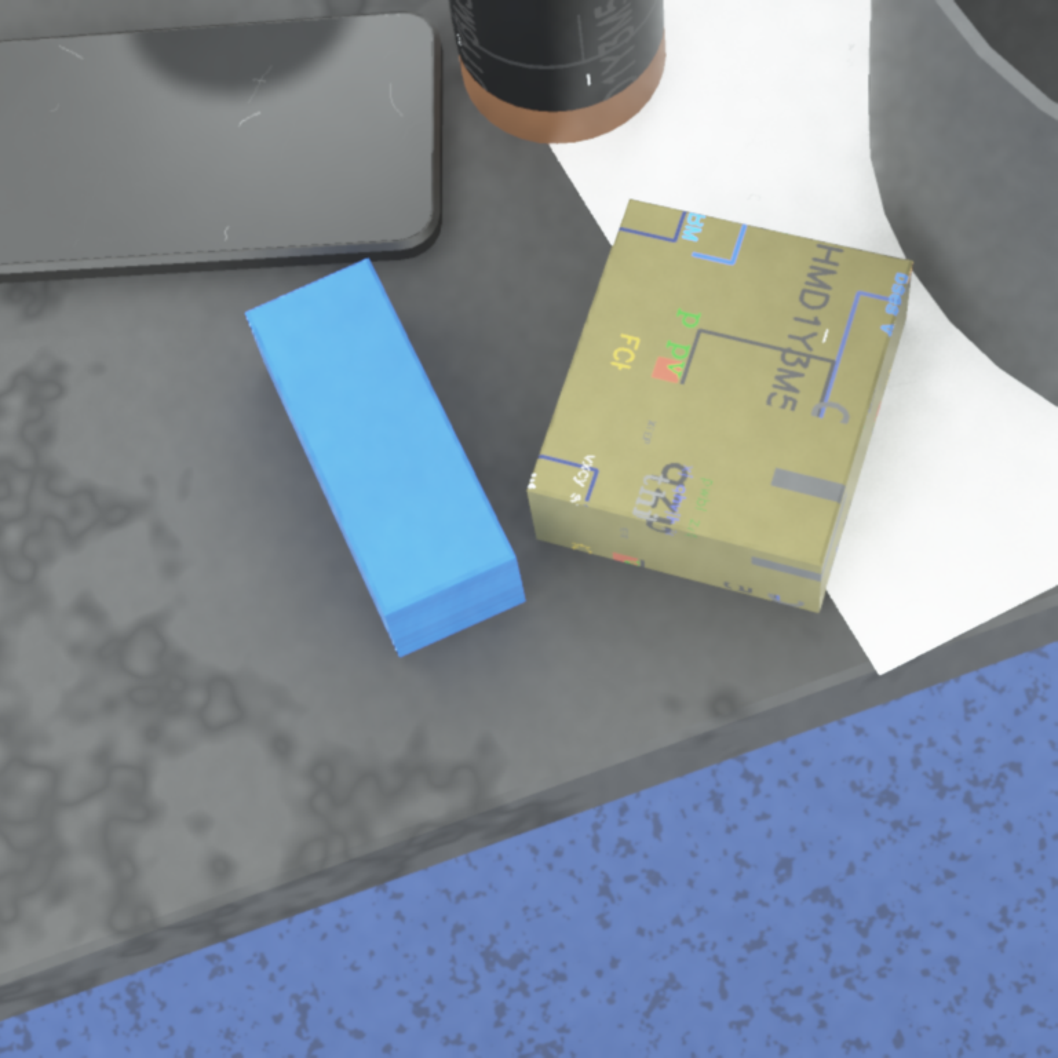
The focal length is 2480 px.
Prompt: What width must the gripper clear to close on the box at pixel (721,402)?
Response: 7 centimeters, roughly.

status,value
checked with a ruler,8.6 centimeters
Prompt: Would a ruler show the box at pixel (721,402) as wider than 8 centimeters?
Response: Yes.

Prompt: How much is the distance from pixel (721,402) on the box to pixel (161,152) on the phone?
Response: It comes to 20.7 centimeters.

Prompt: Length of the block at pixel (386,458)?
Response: 11.2 centimeters end to end.

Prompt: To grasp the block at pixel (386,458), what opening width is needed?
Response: 4.1 centimeters

